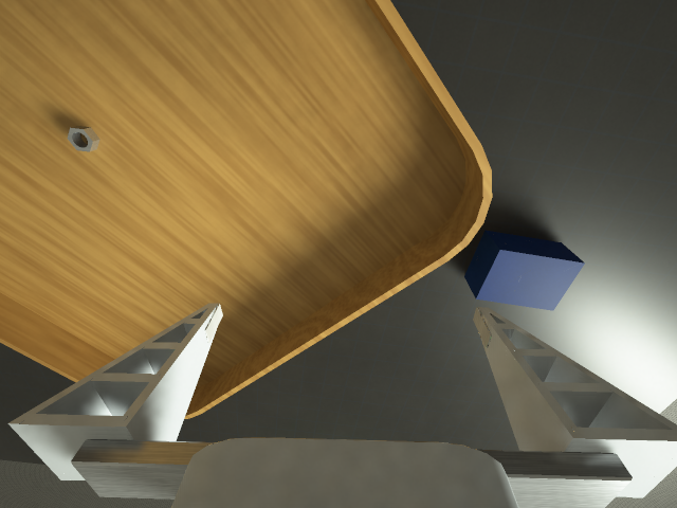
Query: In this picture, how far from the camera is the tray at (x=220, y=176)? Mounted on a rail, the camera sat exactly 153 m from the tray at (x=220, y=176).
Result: 153 m can't be right. It looks like about 153 mm.
